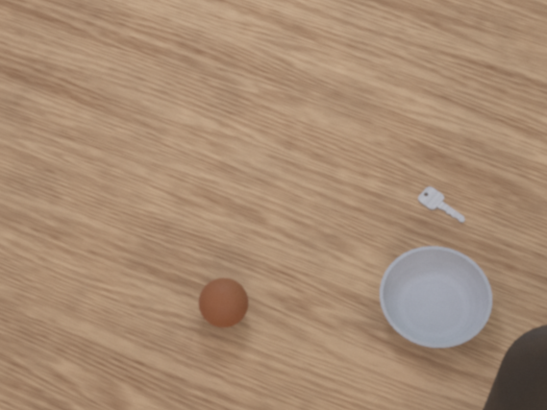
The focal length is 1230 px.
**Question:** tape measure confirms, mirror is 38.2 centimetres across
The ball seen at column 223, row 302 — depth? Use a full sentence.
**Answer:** Along the camera's viewing axis, the ball seen at column 223, row 302 is 103.2 centimetres out.

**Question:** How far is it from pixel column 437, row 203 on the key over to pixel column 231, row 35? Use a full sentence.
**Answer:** In the real scene, pixel column 437, row 203 on the key and pixel column 231, row 35 are separated by 27.5 centimetres, point to point.

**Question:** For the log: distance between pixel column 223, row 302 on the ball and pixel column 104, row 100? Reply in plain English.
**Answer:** Straight-line distance, pixel column 223, row 302 on the ball to pixel column 104, row 100: 26.8 centimetres.

